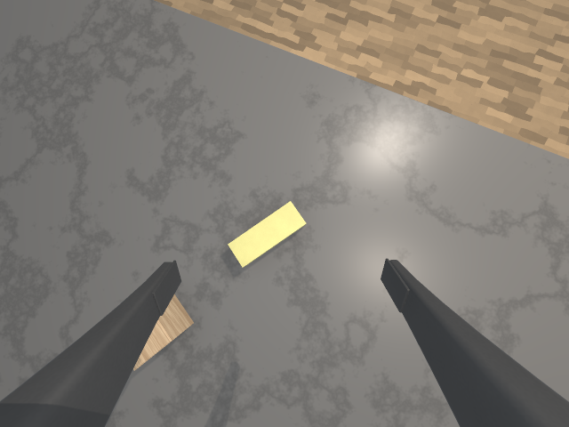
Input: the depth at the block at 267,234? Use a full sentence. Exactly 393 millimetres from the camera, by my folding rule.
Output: The depth at the block at 267,234 is 393 millimetres.
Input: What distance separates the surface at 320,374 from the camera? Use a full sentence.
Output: Seen from the camera, the surface at 320,374 lies at a depth of 400 millimetres.
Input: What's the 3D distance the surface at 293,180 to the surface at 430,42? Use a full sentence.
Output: Taking depth into account, the surface at 293,180 and the surface at 430,42 are 2106 millimetres apart.
